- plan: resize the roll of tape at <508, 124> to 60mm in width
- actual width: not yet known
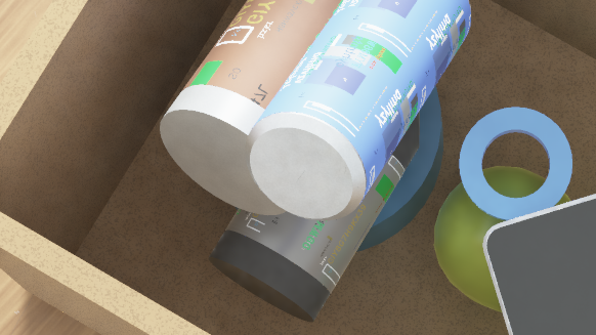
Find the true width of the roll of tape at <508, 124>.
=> 52mm.
